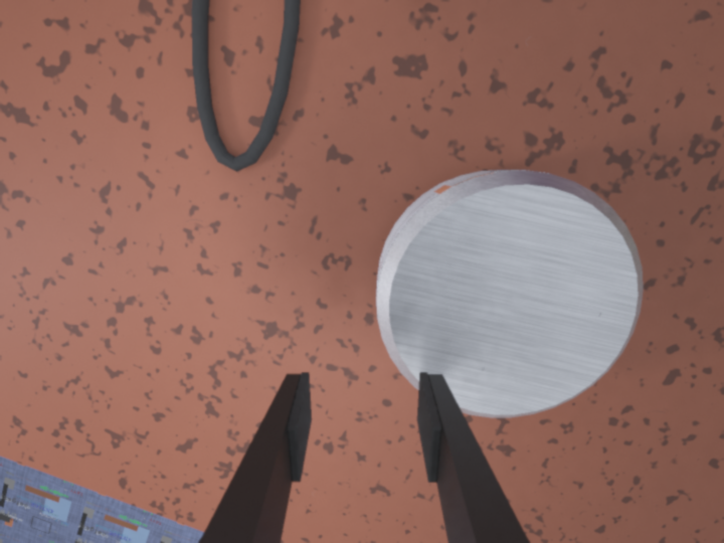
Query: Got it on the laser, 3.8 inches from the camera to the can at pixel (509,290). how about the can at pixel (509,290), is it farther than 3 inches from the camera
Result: Yes
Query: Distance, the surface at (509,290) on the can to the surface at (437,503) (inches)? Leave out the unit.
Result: 3.9
